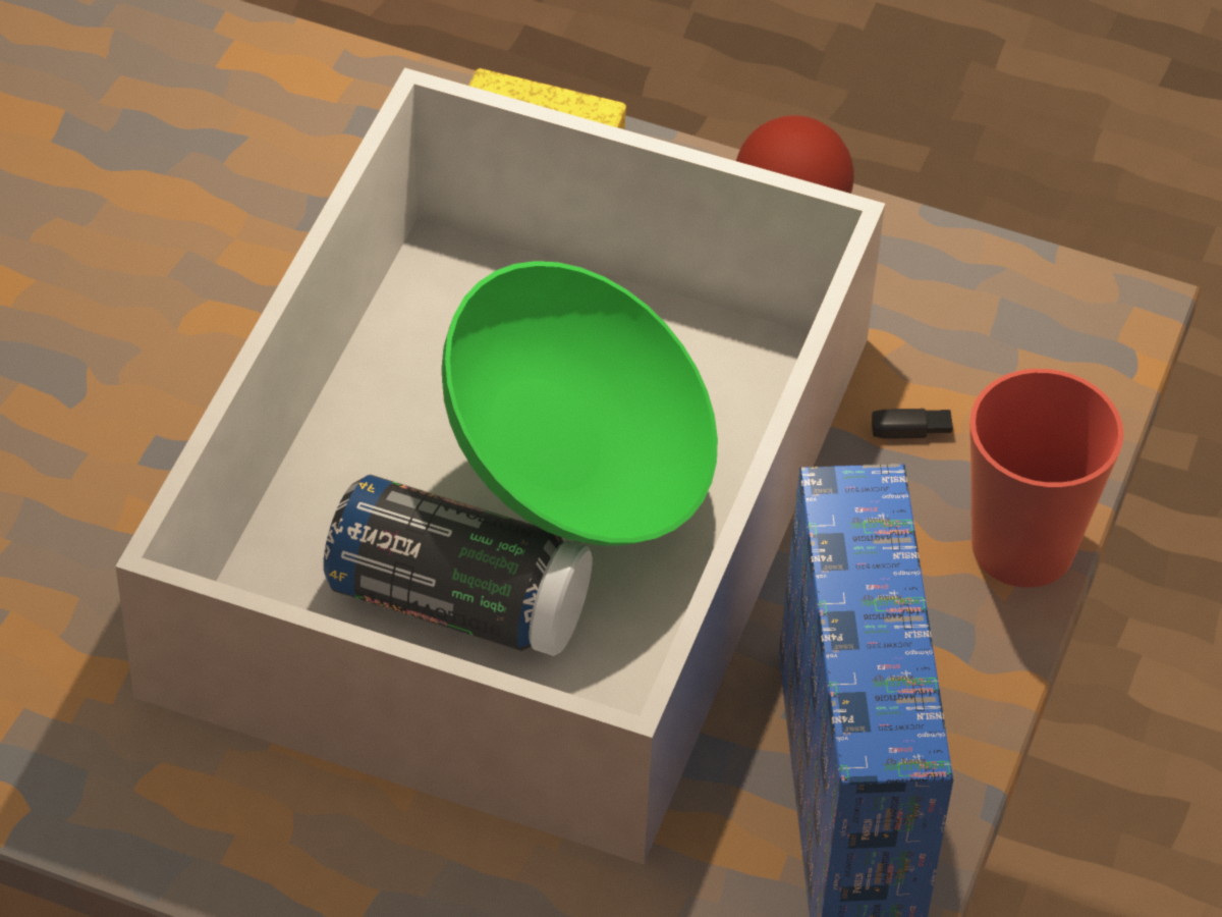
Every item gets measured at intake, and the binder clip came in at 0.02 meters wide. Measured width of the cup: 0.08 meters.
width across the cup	0.08 meters.
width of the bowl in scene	0.18 meters.
